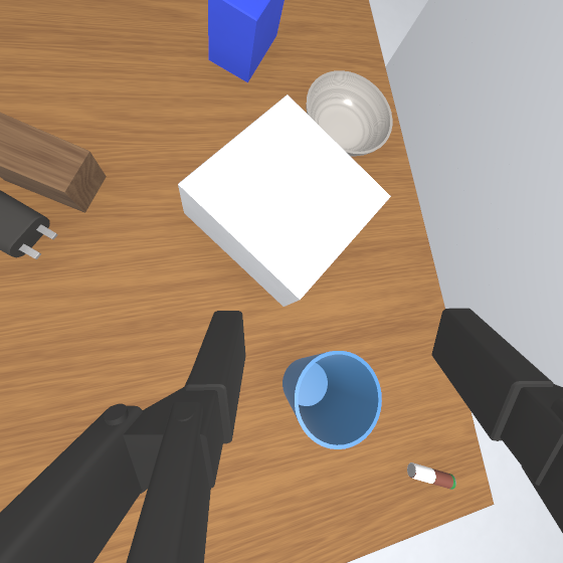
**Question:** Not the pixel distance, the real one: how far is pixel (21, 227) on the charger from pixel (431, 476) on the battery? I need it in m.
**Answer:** Around 0.458 meters.

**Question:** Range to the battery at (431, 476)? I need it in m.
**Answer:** Roughly 0.314 meters.

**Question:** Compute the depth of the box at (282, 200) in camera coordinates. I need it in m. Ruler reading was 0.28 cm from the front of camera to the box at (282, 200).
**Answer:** Roughly 0.277 meters. The 0.28 cm figure must have the wrong number or unit.

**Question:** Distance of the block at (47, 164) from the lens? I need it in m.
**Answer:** 0.256 meters.

